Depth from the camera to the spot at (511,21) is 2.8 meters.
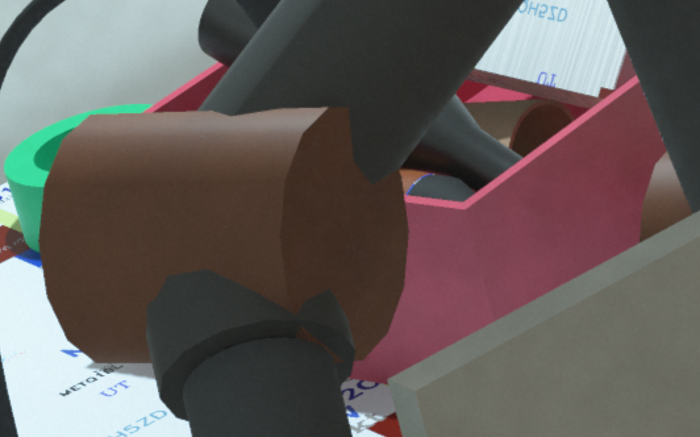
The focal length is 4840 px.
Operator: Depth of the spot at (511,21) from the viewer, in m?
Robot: 2.8 meters
